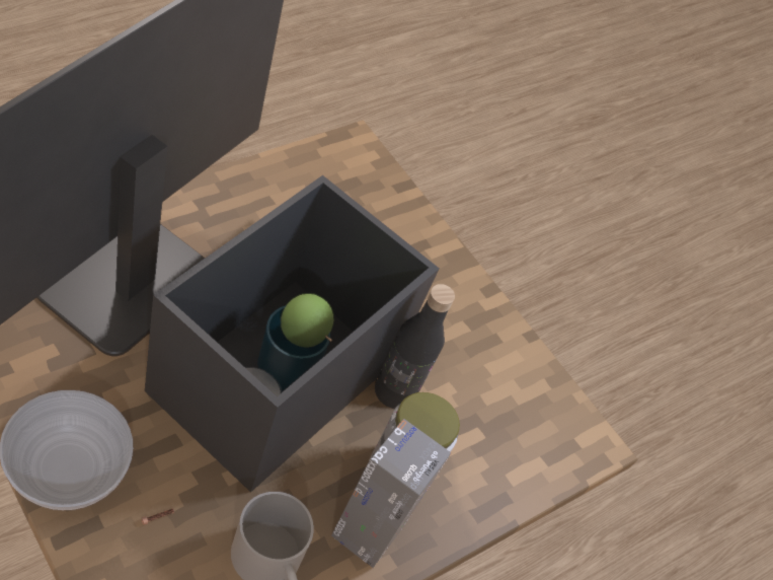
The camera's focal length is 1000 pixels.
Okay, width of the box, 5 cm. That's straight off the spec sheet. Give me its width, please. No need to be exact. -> 5 cm
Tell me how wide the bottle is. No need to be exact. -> 4 cm
